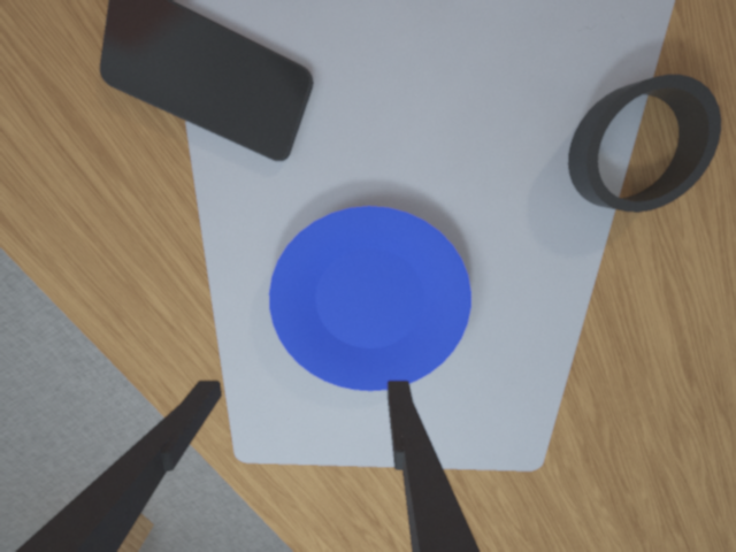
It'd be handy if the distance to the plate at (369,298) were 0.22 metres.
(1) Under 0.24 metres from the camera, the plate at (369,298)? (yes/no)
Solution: No.
